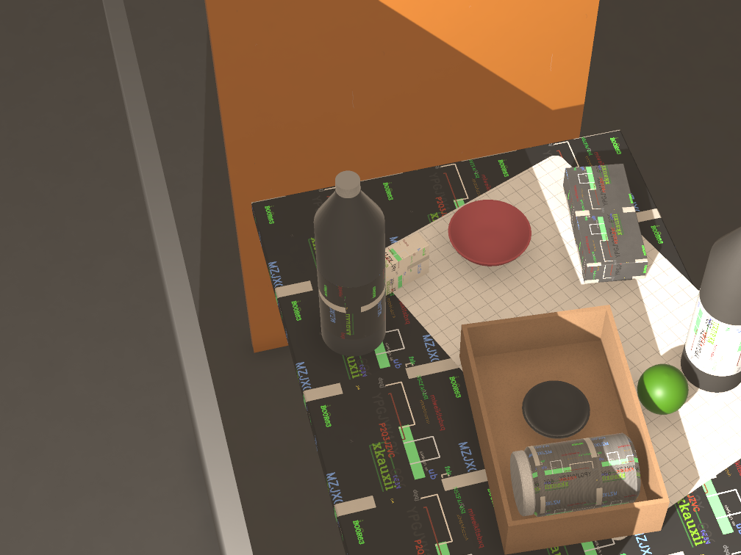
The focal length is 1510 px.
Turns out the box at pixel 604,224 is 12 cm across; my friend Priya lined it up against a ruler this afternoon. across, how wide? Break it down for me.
True size = 12.0 cm (from the question)
So the width is 12.0 cm.
